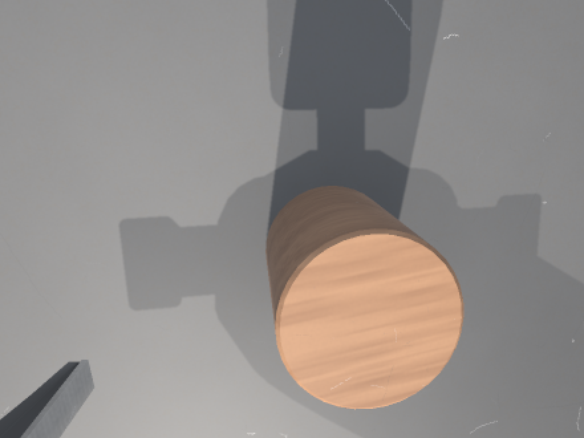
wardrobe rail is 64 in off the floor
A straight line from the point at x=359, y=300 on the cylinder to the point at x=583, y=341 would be 5 in long.
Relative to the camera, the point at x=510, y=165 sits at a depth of 7 in.
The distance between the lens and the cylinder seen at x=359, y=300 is 4 in.
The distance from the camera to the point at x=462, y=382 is 7 in.
